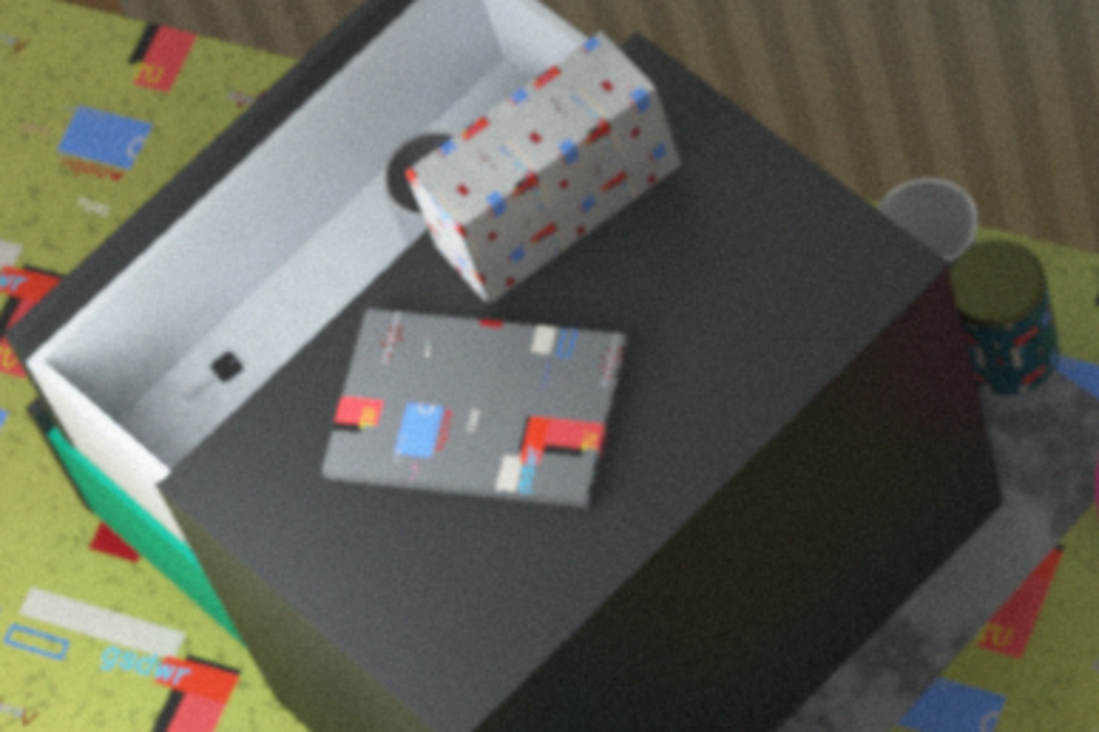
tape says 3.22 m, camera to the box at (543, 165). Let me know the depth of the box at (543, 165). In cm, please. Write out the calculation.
Distance from the camera ≈ 322.0 cm (from the question)
There's nothing to calculate: the depth is 322.0 cm.
